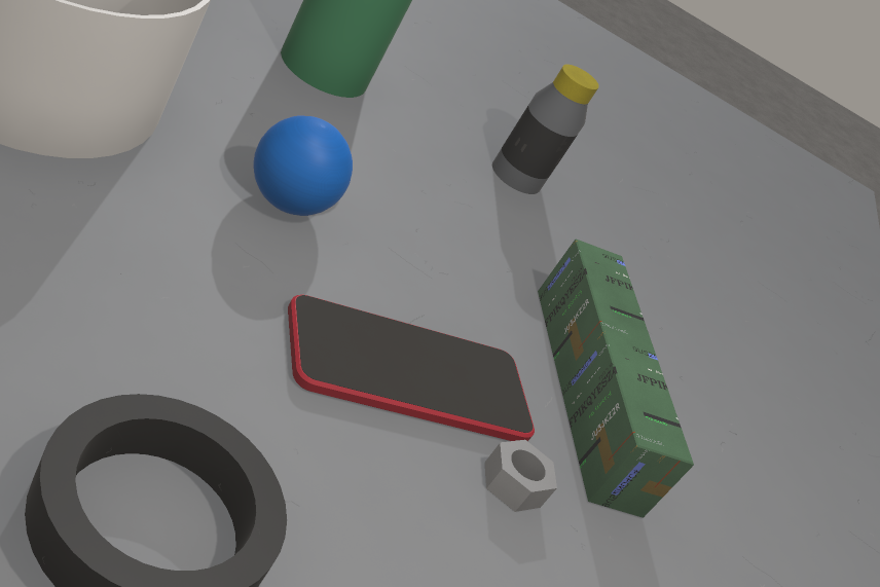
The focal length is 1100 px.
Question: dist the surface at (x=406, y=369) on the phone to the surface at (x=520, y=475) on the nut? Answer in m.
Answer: In the real scene, the surface at (x=406, y=369) on the phone and the surface at (x=520, y=475) on the nut are separated by 0.085 m, point to point.

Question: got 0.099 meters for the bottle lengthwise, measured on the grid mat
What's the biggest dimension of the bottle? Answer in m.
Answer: The longest visible dimension of the bottle is 0.099 m.

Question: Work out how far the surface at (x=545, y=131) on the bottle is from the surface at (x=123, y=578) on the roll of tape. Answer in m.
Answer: A straight line from the surface at (x=545, y=131) on the bottle to the surface at (x=123, y=578) on the roll of tape would be 0.504 m long.

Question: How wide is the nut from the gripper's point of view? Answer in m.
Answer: Measured across, the nut comes to 0.036 m.

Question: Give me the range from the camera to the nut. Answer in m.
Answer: Seen from the camera, the nut lies at a depth of 0.562 m.

